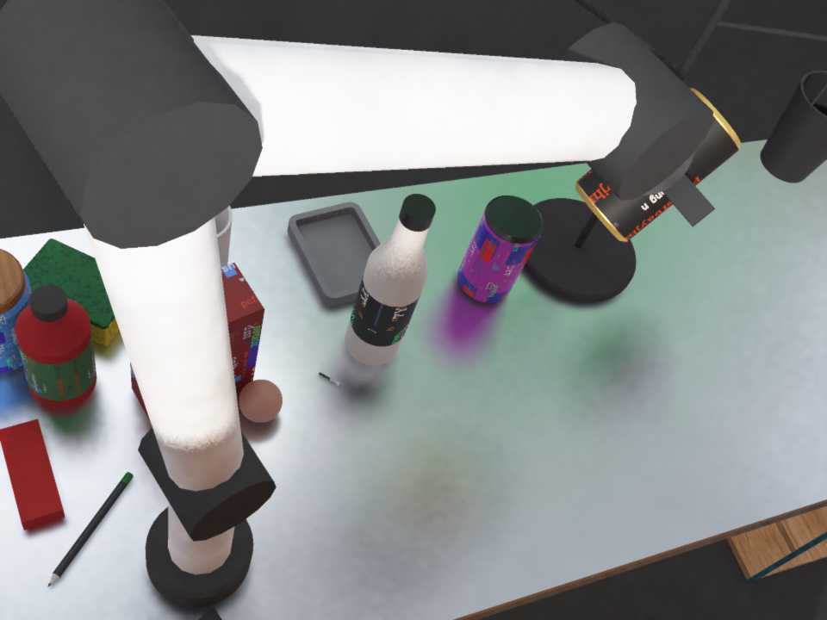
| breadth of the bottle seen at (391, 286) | 5.8 cm |
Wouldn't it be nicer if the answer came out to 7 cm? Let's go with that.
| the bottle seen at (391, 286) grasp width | 5.8 cm |
